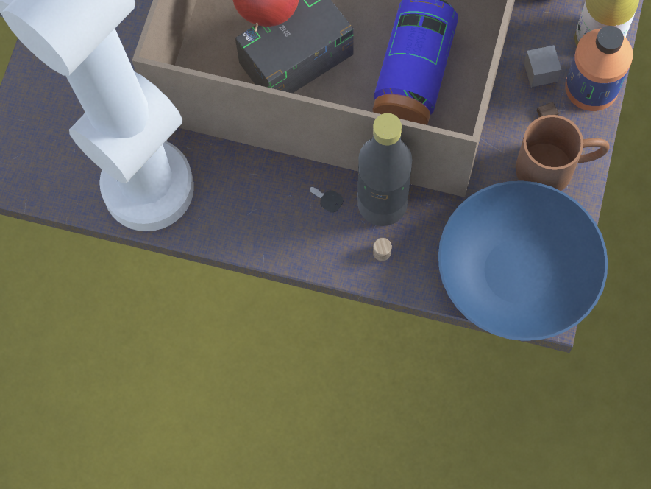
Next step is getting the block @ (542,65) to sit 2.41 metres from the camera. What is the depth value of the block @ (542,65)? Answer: 1.73 metres.
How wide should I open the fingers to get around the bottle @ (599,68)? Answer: 0.06 metres.
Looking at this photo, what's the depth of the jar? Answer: 1.7 metres.
